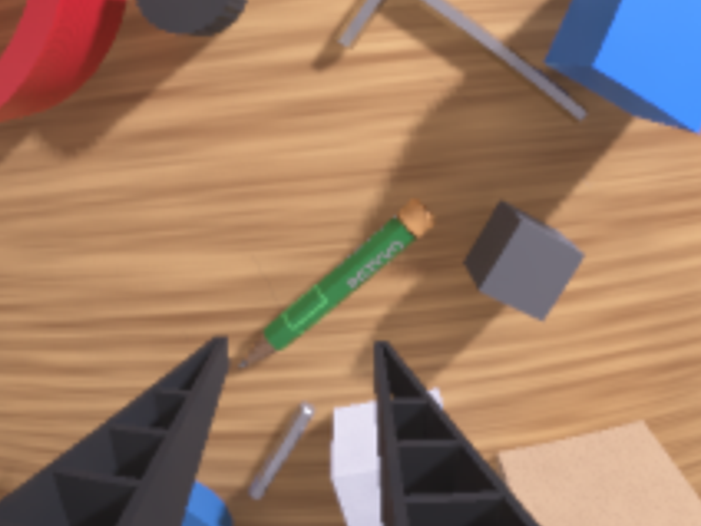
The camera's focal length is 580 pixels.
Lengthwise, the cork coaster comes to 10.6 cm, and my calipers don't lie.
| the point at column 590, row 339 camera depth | 21.2 cm. |
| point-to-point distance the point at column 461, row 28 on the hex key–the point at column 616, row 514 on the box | 17.5 cm. |
